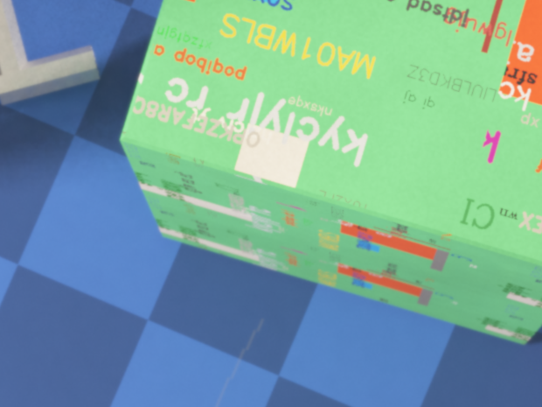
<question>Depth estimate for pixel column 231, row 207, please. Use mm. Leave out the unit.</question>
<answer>652</answer>
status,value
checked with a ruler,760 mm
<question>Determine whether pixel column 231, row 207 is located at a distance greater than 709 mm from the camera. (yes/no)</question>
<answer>Yes.</answer>
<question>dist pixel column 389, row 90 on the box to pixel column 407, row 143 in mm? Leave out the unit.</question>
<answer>13</answer>
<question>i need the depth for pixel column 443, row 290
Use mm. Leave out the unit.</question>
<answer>801</answer>
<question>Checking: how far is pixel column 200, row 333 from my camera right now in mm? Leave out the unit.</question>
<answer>885</answer>
